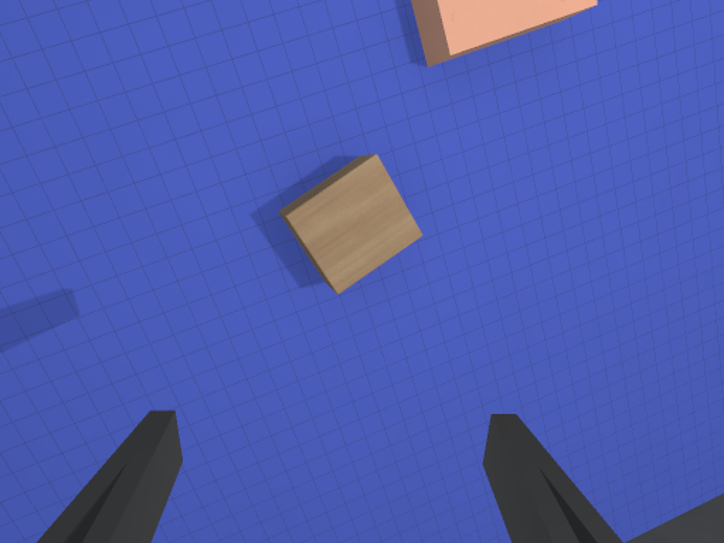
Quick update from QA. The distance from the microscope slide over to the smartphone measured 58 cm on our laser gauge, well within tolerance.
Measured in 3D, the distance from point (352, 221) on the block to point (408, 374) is 11.1 cm.
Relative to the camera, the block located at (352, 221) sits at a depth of 23.2 cm.
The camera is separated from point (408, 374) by 29.2 cm.
